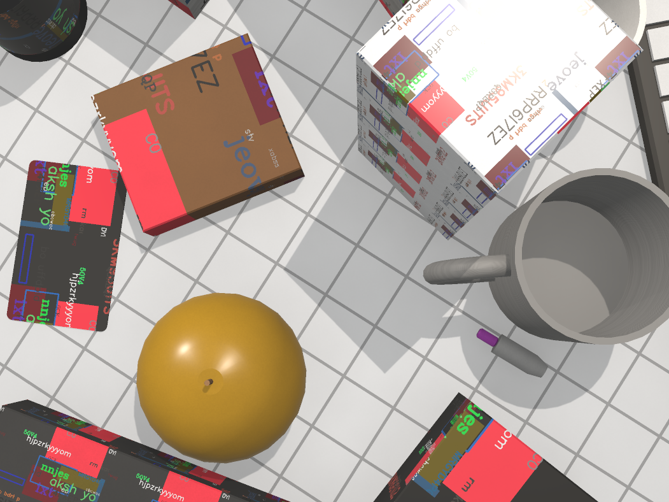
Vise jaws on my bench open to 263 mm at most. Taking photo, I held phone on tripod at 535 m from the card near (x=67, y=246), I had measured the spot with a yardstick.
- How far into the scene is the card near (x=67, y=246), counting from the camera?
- It looks closer to 535 mm, so I'd double-check that 535 m.
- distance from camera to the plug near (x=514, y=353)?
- Approx. 515 mm
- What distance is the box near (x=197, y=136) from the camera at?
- Approx. 509 mm
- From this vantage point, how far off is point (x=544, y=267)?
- Approx. 525 mm
